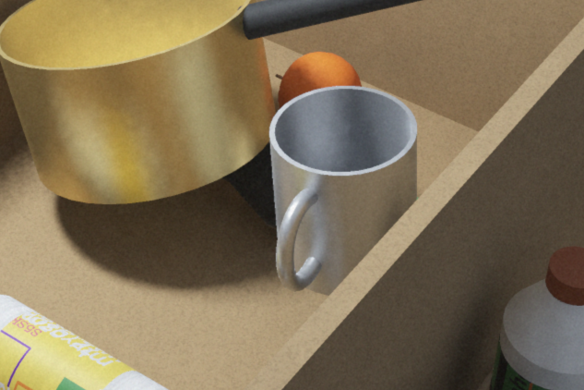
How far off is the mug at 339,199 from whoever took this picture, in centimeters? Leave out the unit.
74.9

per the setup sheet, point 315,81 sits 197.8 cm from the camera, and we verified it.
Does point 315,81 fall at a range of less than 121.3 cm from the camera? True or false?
False

